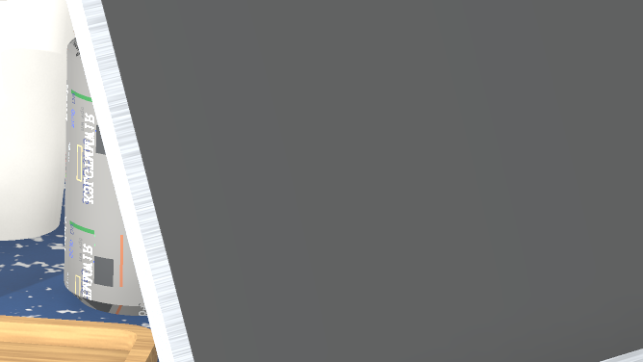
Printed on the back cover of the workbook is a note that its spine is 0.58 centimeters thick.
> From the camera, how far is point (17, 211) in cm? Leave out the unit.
242
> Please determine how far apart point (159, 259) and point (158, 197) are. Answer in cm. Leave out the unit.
2
